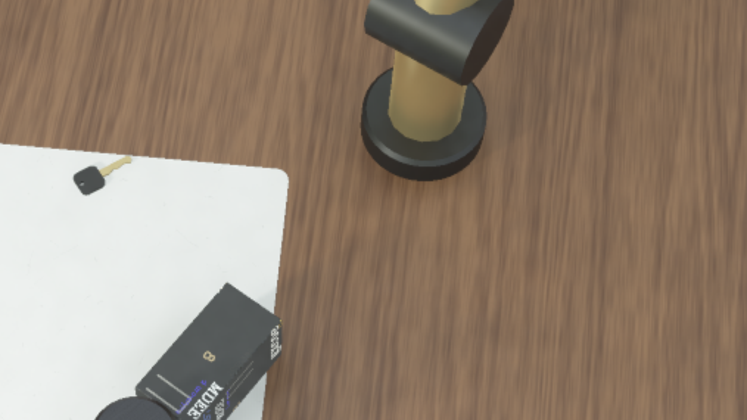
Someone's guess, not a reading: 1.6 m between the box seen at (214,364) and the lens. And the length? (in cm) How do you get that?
Depth ≈ 147.6 cm
Opposite edges: (172, 412), (261, 306)
Apparent size = √((261 − 172)² + (412 − 306)²) = 138 px
Focal length ≈ 1750 px
True size = depth × apparent size / focal length = 147.6 × 138 / 1750 = 11.6 cm
